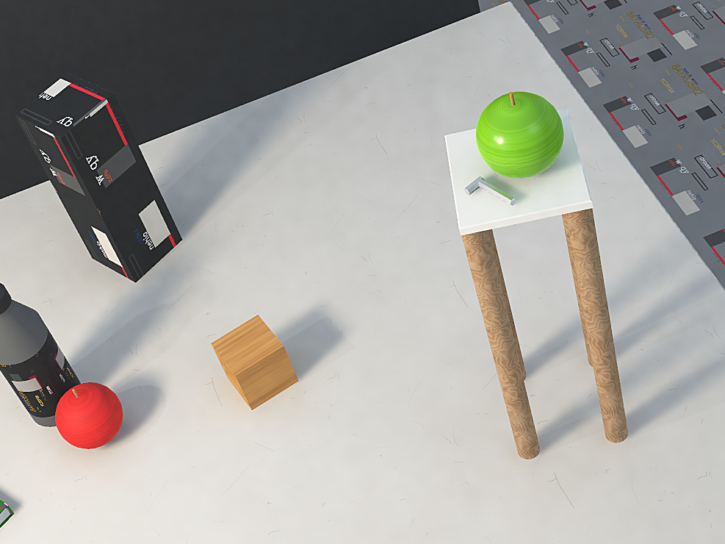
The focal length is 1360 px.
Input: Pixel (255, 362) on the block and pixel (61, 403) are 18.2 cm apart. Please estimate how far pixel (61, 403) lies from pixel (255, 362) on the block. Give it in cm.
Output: 18.2 cm
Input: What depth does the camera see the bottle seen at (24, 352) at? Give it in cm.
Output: 121.4 cm
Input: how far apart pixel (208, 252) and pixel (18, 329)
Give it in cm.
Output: 25.4 cm
